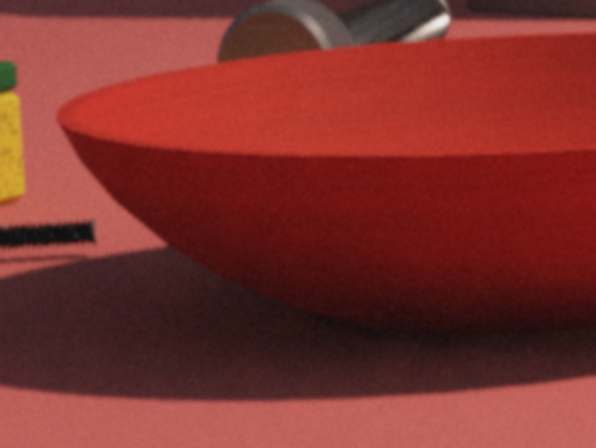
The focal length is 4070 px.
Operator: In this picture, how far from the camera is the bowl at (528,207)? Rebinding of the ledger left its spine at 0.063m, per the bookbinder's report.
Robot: 0.647m
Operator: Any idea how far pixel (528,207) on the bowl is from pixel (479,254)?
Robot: 0.014m
